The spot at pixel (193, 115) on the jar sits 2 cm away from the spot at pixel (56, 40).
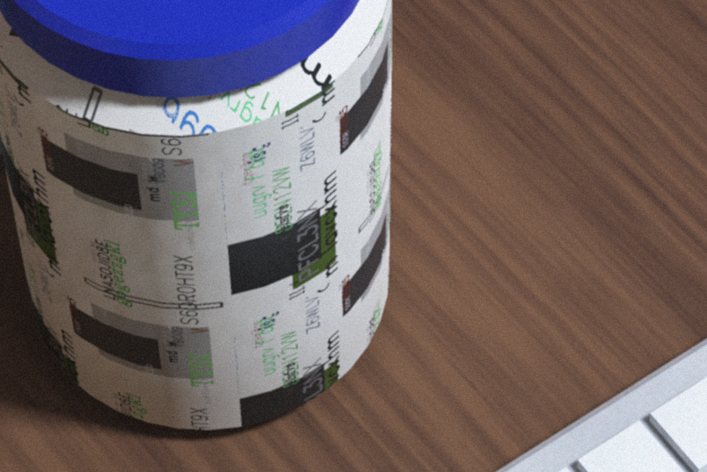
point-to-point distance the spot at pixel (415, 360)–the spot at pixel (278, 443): 2.6 cm
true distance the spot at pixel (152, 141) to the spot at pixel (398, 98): 10.8 cm
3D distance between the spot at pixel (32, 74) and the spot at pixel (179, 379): 6.6 cm
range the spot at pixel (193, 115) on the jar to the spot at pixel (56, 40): 2 cm
